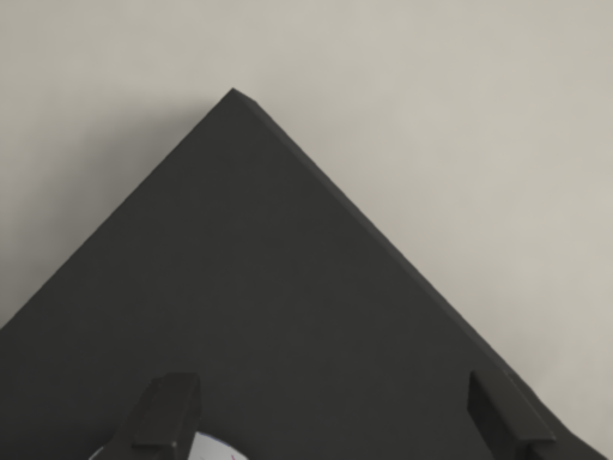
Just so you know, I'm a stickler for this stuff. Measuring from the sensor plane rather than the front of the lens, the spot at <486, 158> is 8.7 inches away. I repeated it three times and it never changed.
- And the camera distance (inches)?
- 8.7 inches.
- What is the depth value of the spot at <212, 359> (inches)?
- Approximately 7.7 inches.
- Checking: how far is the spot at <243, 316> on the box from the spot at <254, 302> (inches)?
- Approximately 0.3 inches.
